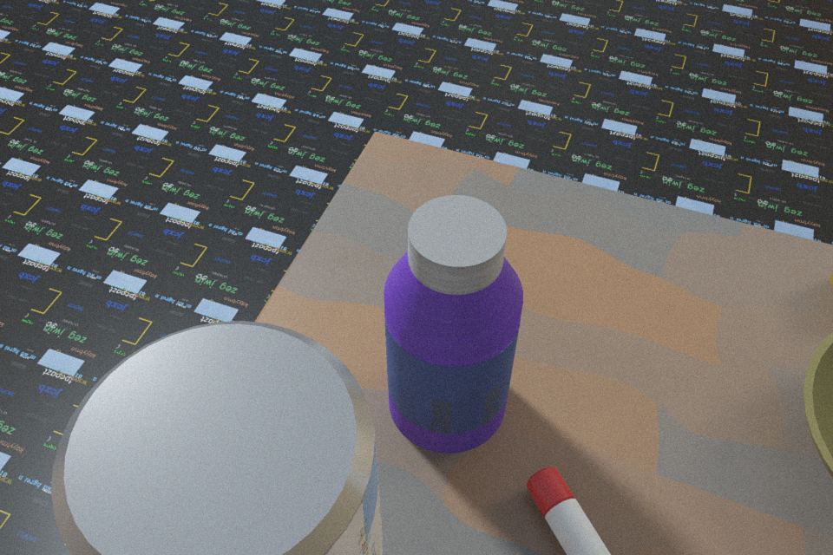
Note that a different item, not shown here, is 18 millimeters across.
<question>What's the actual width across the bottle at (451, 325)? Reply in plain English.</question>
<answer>43 millimeters, roughly.</answer>
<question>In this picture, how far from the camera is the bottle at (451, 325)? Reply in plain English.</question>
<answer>Looks like 249 millimeters.</answer>
